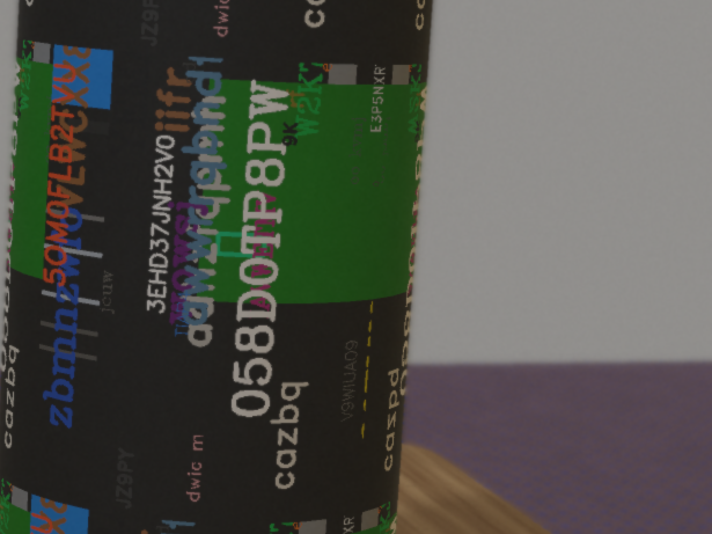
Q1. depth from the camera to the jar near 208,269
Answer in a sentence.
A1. I'd say 34.2 centimetres.

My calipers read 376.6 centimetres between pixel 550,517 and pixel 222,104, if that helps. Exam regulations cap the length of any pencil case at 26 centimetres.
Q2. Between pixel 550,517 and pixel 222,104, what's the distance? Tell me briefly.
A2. Straight line: 376.6 centimetres.

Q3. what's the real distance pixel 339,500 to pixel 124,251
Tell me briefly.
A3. Straight line: 5.2 centimetres.

